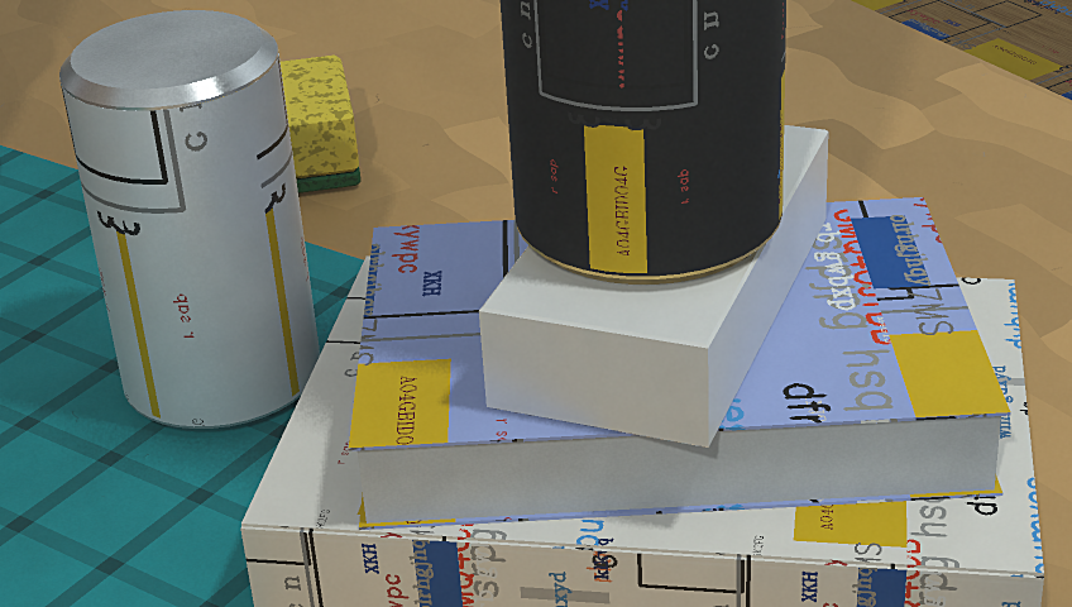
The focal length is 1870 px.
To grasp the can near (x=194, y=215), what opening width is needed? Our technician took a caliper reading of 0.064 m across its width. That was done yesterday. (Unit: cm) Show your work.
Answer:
Physical span ≈ 6.4 cm (given)
Answer: 6.4 cm
